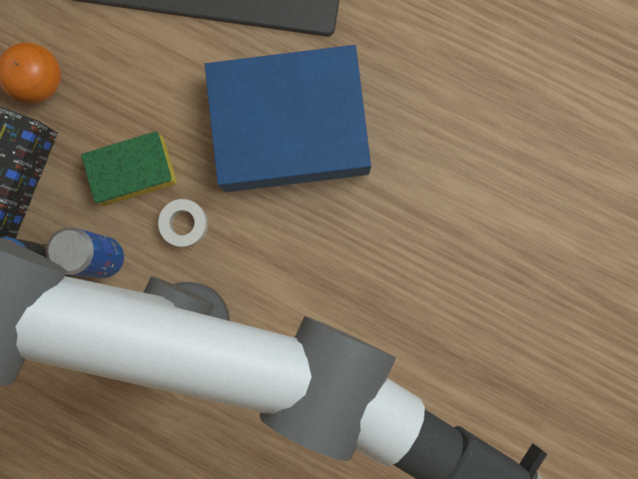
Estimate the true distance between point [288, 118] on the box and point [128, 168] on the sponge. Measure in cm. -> 20.9 centimeters
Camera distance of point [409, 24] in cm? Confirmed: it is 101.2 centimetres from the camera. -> 101.2 centimeters
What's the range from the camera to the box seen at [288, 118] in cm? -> 94 centimeters
